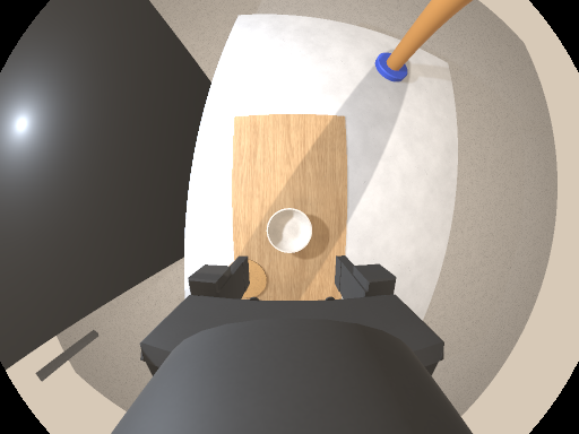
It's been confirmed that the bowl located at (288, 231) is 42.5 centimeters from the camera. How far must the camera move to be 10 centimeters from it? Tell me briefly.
It works out to 32.5 centimeters.
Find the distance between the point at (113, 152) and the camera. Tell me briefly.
The point at (113, 152) has a depth from the camera of 38.4 centimeters.
